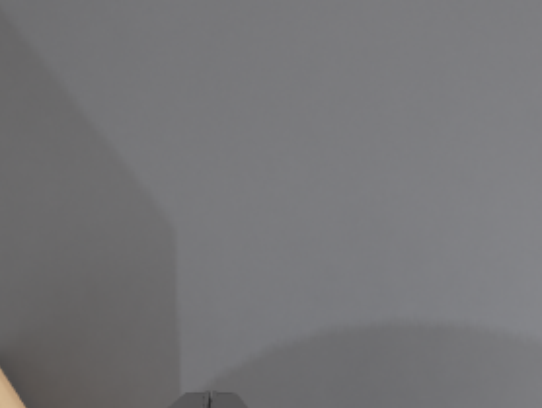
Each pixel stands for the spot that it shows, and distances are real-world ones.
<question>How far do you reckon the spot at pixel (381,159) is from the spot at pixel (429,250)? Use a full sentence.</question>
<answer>The Euclidean distance from the spot at pixel (381,159) to the spot at pixel (429,250) measures 22 mm.</answer>
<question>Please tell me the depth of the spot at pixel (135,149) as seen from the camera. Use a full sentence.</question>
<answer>The scene depth at the spot at pixel (135,149) is 150 mm.</answer>
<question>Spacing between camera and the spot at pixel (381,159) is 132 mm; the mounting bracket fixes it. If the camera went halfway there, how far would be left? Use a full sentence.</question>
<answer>That would be 66 mm.</answer>
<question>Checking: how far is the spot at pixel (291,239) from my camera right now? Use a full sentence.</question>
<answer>The distance between the lens and the spot at pixel (291,239) is 138 mm.</answer>
